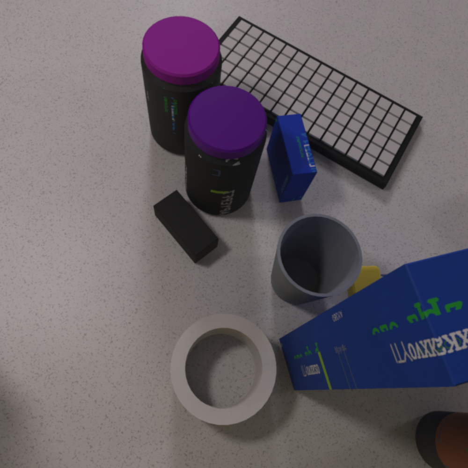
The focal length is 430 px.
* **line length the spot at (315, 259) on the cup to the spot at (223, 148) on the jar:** 7.3 in
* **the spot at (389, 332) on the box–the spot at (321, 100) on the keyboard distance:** 16.8 in
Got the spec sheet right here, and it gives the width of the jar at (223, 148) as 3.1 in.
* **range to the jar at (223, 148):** 15.5 in
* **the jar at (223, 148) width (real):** 3.1 in
